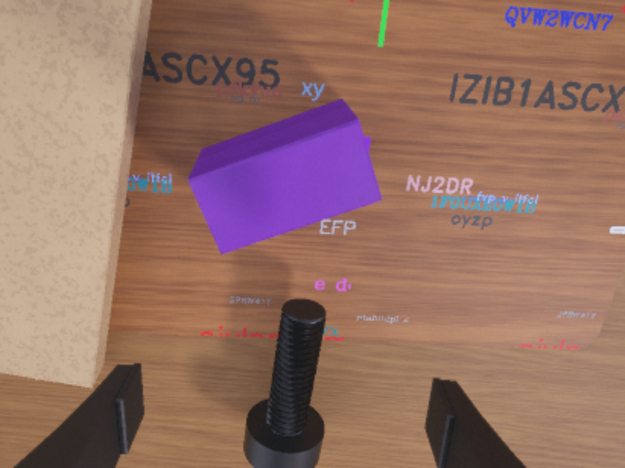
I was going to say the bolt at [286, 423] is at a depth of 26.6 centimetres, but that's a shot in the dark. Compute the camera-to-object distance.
24.2 centimetres
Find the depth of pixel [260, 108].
21.4 centimetres
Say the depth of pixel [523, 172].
23.4 centimetres
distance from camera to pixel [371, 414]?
28.1 centimetres
